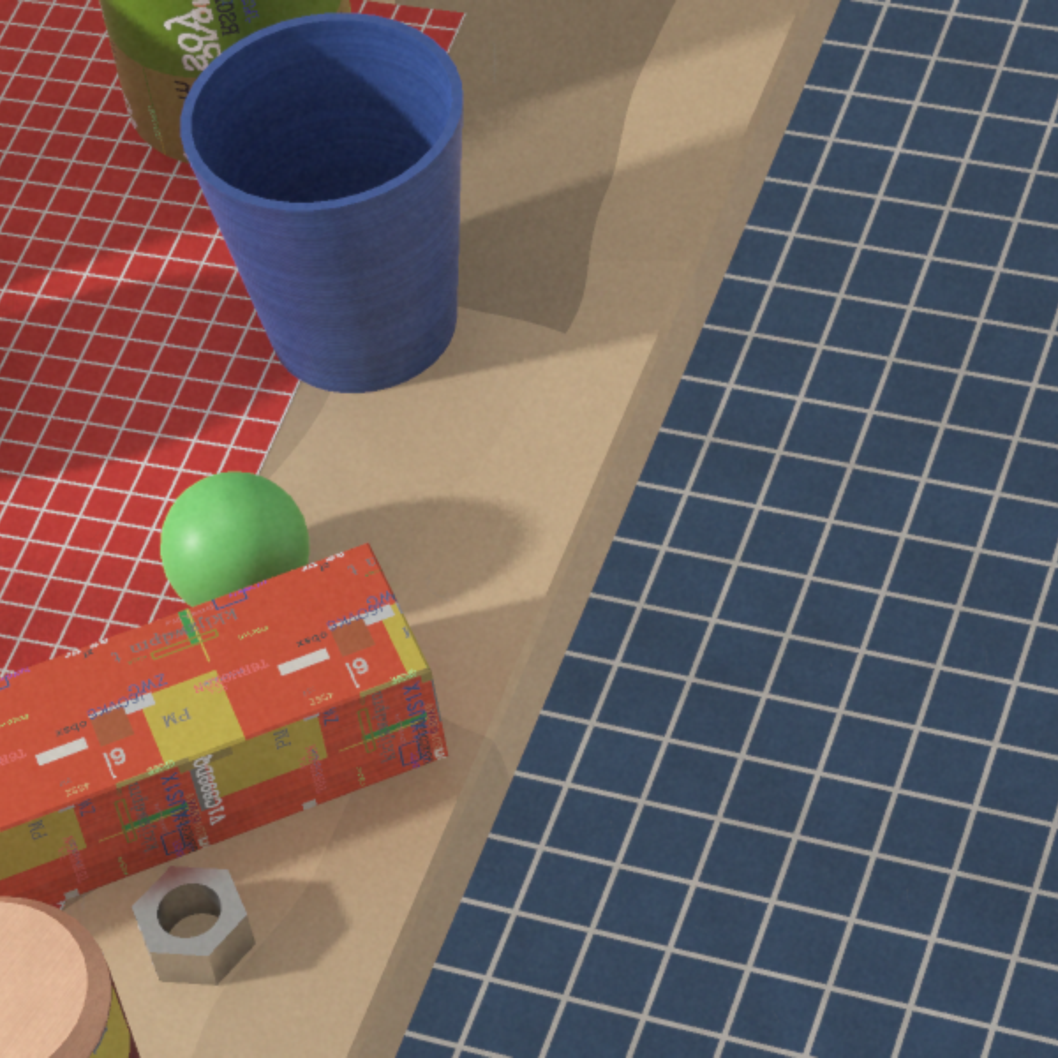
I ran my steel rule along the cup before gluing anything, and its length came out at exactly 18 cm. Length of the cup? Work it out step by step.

Real span = 18.0 cm (given)
So the length is 18.0 cm.
